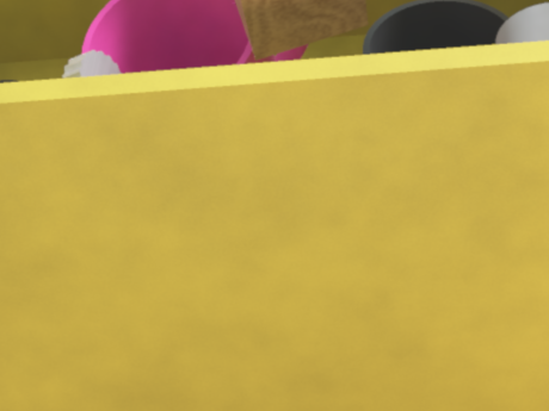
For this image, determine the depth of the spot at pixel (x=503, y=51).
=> 459 mm
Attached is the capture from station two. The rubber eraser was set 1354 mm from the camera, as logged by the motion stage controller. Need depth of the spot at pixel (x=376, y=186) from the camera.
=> 494 mm
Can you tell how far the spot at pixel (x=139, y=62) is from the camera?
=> 646 mm
